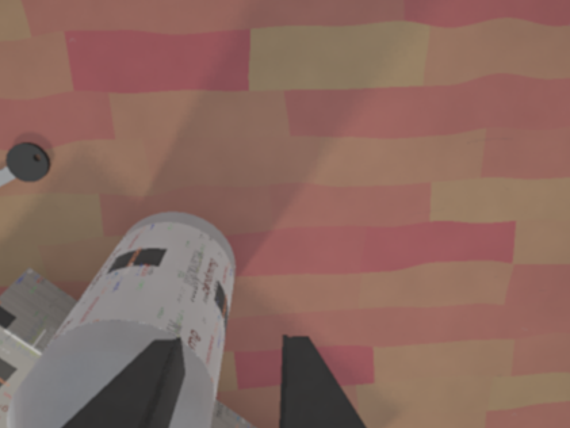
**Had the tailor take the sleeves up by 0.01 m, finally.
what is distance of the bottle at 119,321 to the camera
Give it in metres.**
0.18

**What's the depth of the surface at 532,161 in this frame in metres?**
0.27

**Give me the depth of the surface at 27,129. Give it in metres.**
0.25

